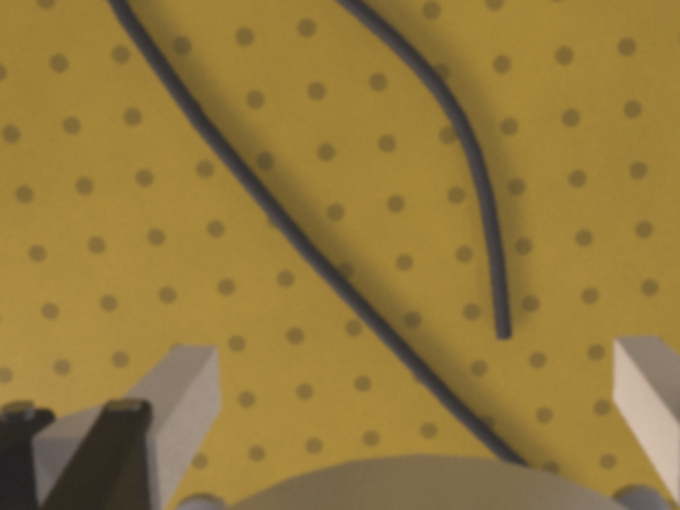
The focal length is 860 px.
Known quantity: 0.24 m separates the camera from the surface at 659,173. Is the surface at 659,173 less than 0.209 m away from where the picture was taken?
no
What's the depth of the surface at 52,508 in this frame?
about 0.087 m
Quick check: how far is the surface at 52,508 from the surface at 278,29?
about 0.175 m
